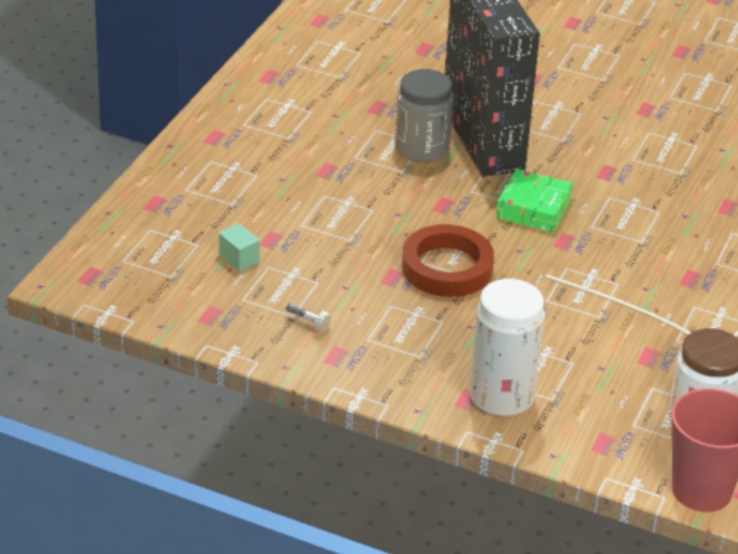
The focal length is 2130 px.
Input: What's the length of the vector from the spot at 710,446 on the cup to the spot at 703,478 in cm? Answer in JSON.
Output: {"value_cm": 5}
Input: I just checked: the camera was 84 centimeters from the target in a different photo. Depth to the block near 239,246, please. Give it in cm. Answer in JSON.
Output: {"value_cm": 252}
